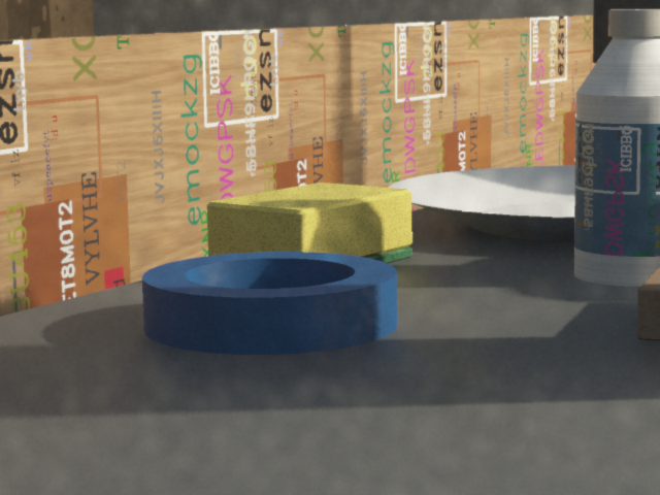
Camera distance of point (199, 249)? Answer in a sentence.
The camera is 141 centimeters from point (199, 249).
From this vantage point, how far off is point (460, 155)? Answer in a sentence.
That's 184.5 centimeters.
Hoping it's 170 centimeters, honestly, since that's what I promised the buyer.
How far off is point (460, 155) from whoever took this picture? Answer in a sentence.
The camera is 184.5 centimeters from point (460, 155).
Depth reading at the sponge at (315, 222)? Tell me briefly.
76.8 centimeters or so.
